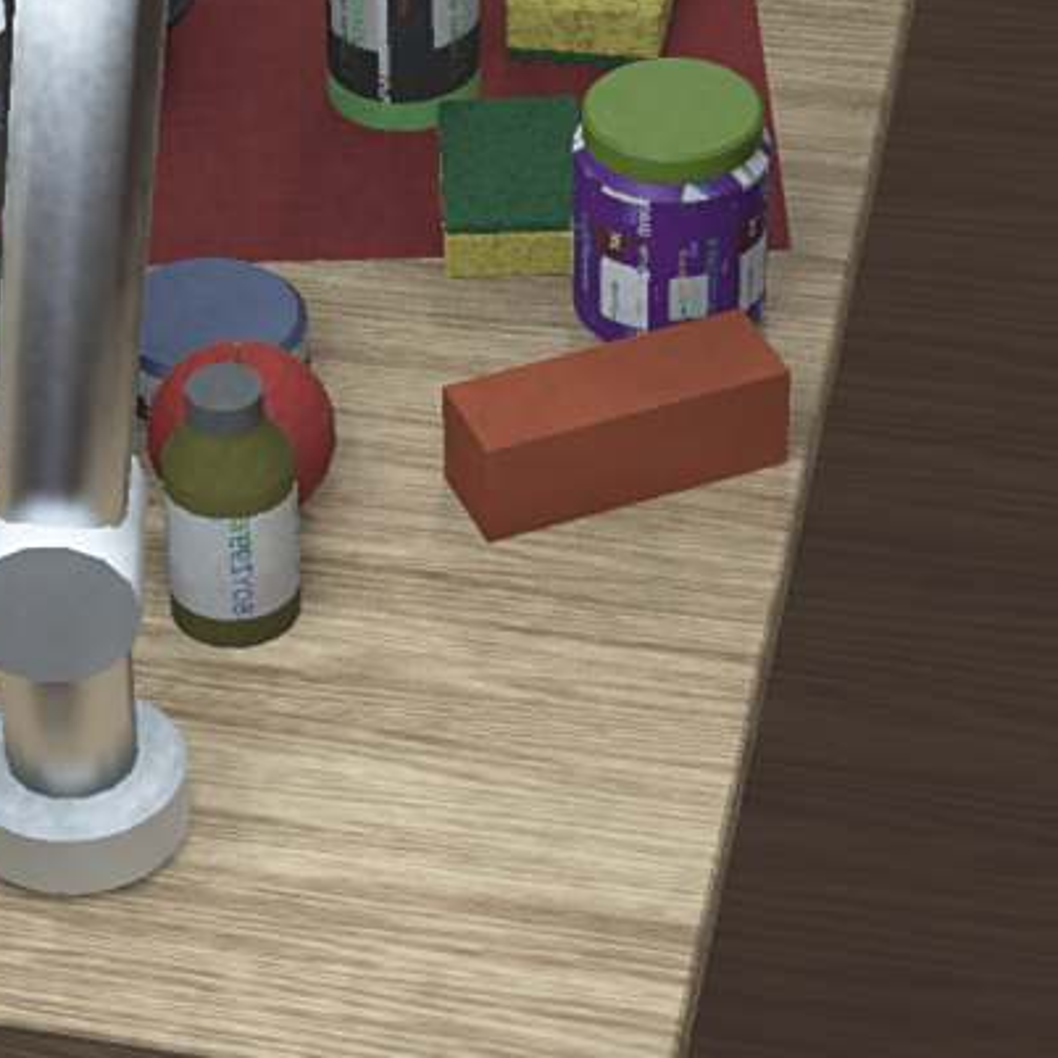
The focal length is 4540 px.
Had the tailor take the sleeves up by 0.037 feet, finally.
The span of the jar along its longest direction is 0.4 feet.
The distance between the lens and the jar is 6.1 feet.
